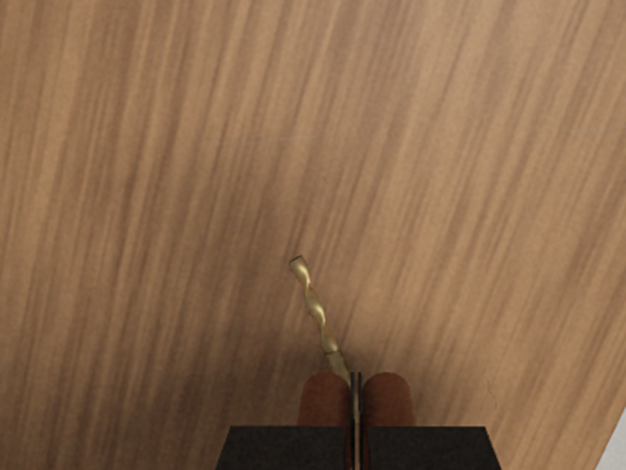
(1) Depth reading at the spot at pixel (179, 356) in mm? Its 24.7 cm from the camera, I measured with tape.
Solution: 247 millimeters.
